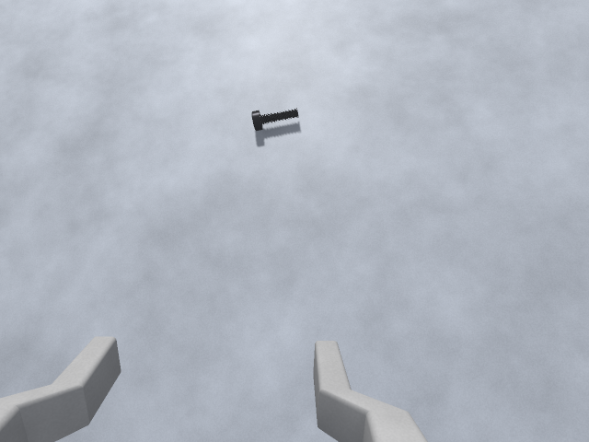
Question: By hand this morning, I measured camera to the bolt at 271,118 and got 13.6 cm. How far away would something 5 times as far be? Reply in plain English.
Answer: It works out to 68 cm.

